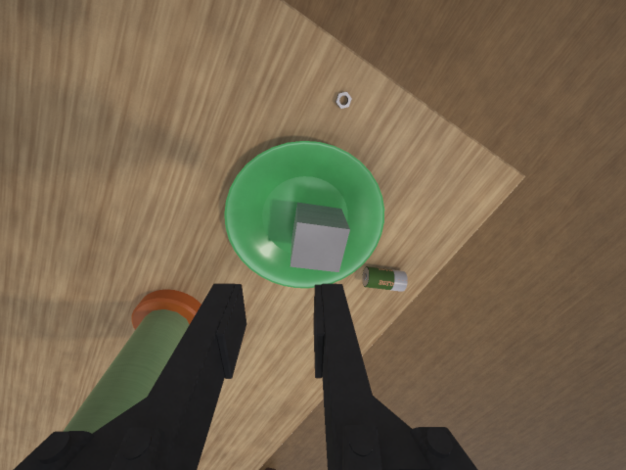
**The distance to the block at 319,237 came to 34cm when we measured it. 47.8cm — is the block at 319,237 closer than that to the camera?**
Yes.

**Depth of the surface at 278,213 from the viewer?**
40.2cm.

